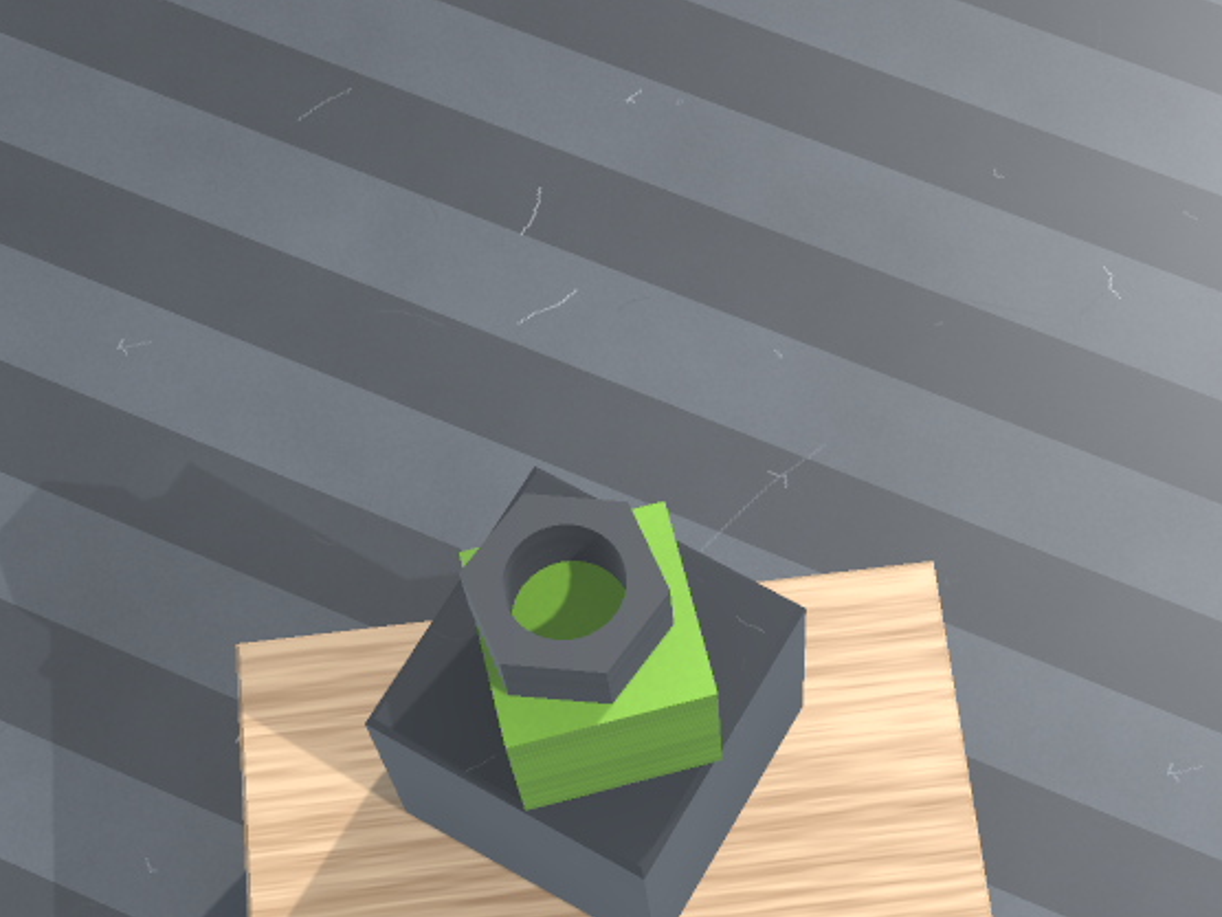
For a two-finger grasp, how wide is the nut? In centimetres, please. 1.9
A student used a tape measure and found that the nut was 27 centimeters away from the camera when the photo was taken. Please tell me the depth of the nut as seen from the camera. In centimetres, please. 27
